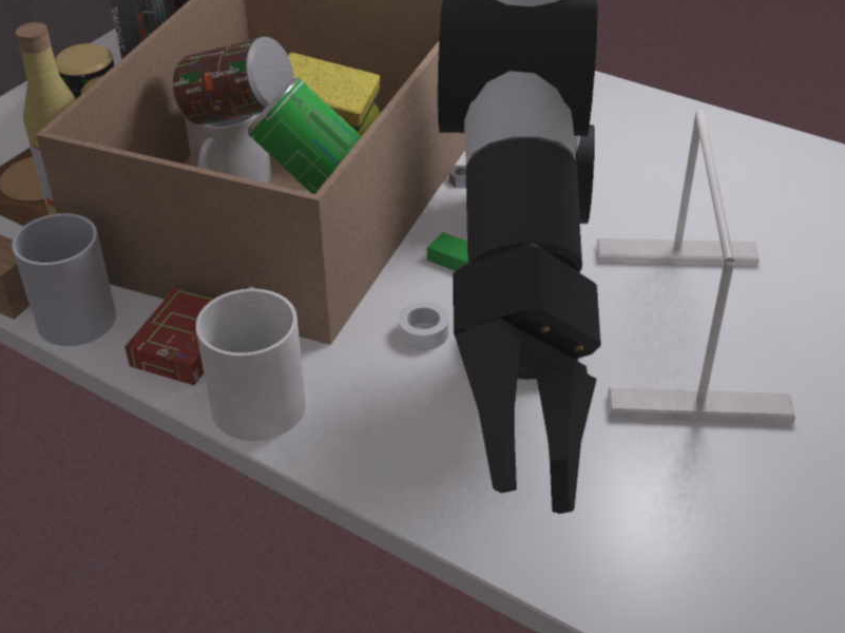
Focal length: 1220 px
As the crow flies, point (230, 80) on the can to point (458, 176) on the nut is 0.281 m.
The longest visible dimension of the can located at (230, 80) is 0.126 m.
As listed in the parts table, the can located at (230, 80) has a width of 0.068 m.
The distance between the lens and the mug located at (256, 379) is 0.983 m.
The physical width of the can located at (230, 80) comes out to 0.068 m.
